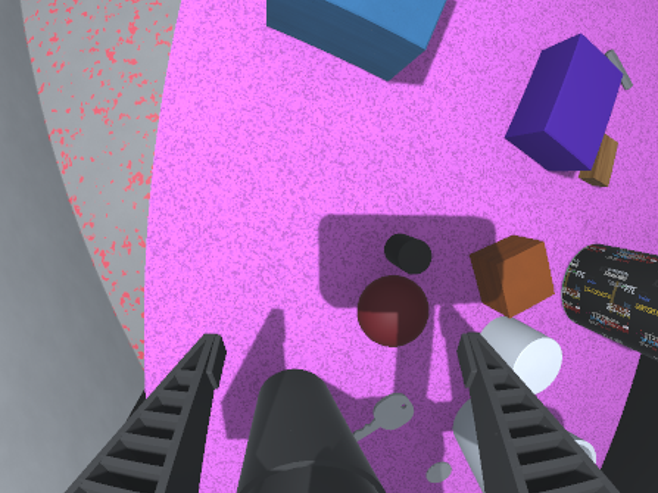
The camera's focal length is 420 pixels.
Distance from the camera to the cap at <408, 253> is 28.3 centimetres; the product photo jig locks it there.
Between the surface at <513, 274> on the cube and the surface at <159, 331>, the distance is 27.2 centimetres.
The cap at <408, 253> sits 28.3 centimetres from the camera.
